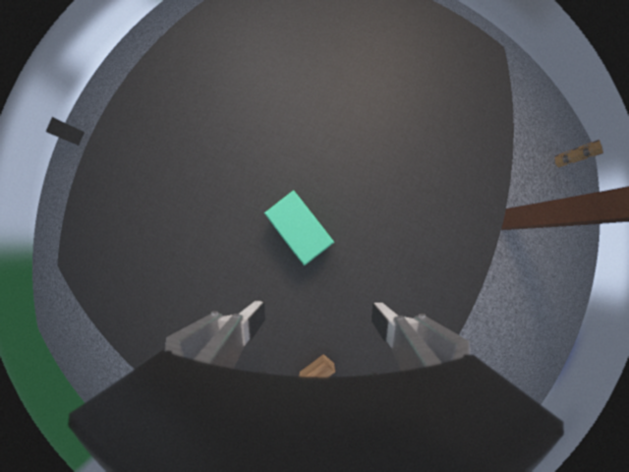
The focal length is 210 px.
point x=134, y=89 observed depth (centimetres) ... 25
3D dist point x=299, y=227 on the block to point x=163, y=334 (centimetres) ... 27
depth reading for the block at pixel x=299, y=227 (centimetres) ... 21
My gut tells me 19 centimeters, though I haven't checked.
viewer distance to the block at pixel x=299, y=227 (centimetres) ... 21
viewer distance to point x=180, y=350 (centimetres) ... 7
